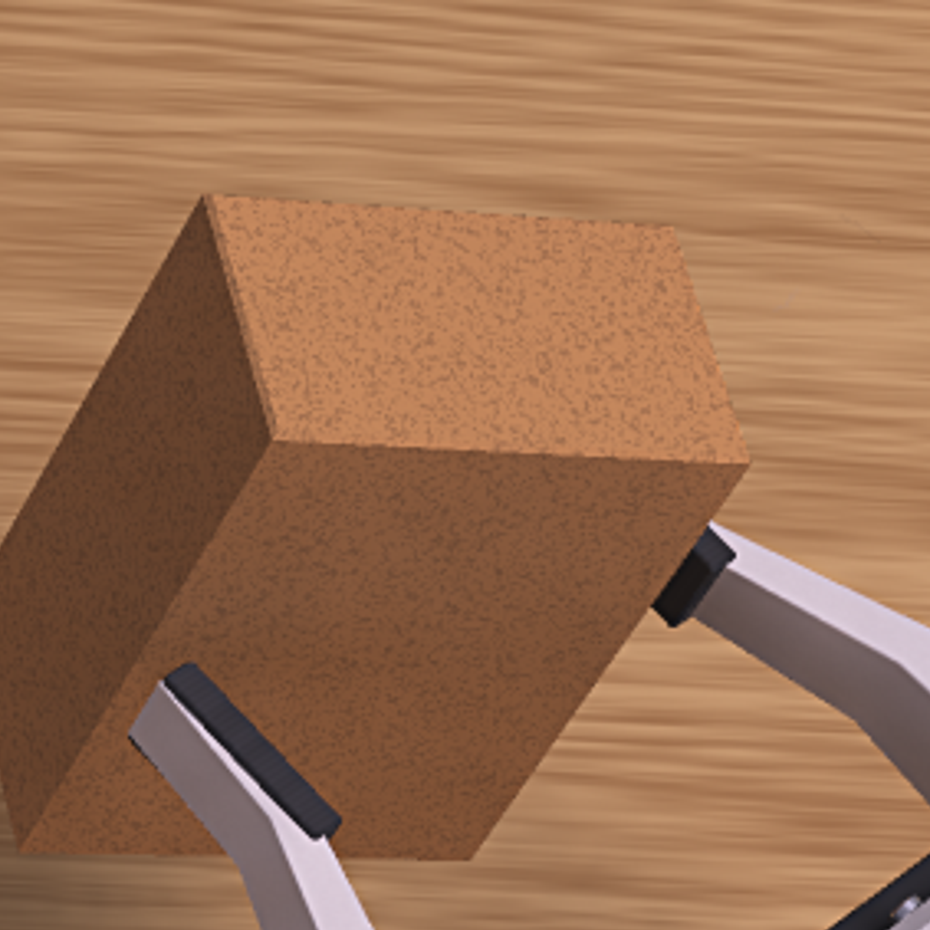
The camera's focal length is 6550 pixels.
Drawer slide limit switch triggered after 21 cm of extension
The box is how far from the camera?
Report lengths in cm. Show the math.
Real span: about 9.4 cm
Opposite edges: (13, 522), (703, 535)
Span in pixels = sqrt((703 - 13)^2 + (535 - 522)^2) = 690 px
Distance from the camera = focal length * real span / span in pixels = 6550 * 9.4 / 690 = 89.2 cm
